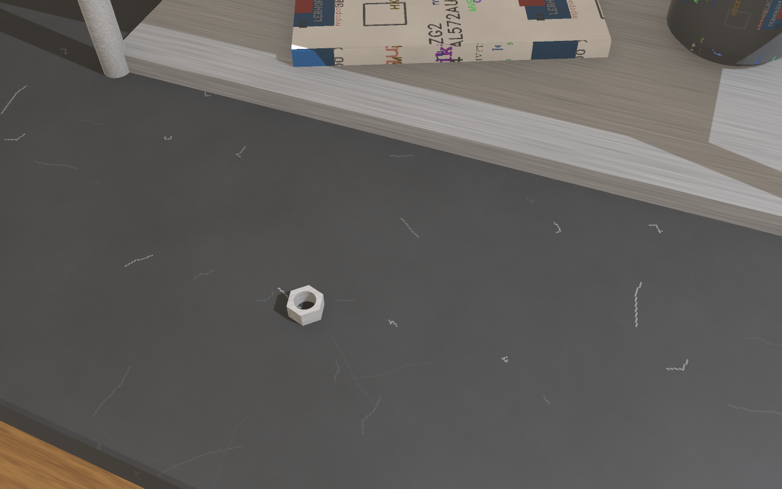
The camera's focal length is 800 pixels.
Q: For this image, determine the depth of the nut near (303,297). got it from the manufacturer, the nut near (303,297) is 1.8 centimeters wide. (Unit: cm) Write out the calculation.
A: Physical size ≈ 1.8 cm (given)
Endpoints: (287, 311), (323, 299)
Size in the image = √((323 − 287)² + (311 − 299)²) = 38 px
Depth = focal length × physical size / size in the image = 800 × 1.8 / 38 = 37.9 cm
